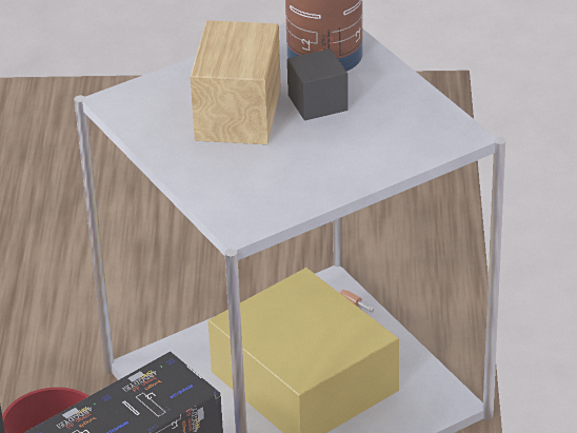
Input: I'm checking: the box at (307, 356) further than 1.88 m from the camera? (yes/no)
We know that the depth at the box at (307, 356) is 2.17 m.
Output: Yes.
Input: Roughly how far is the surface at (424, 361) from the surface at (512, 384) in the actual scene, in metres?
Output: 1.56 m.
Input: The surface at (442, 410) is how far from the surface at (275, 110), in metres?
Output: 0.39 m.
